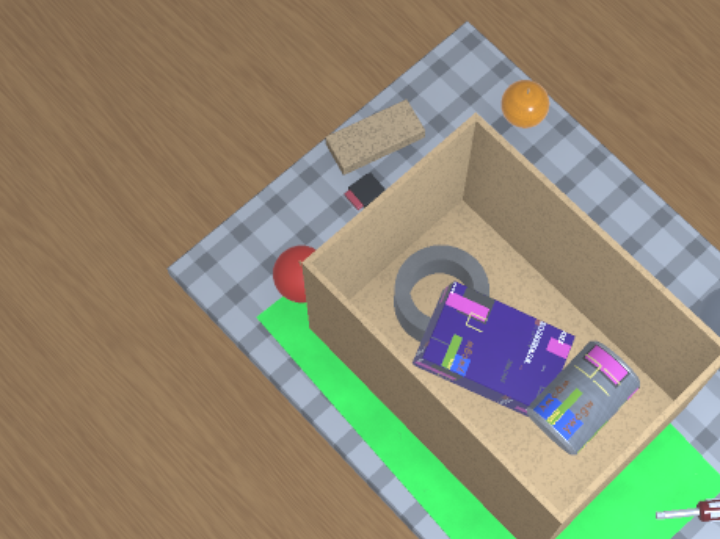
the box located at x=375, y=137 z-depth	1.7 m
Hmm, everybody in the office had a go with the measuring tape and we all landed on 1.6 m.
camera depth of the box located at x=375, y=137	1.6 m
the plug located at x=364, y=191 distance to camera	1.59 m
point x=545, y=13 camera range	2.4 m
